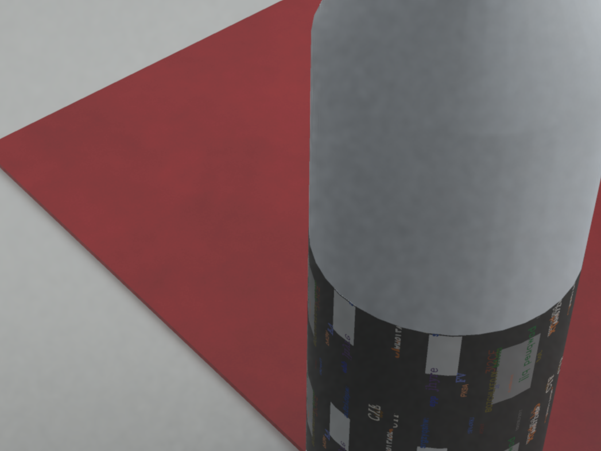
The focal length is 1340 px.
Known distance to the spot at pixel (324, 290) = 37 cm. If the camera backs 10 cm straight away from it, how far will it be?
47 cm
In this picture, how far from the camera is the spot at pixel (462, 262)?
33 cm
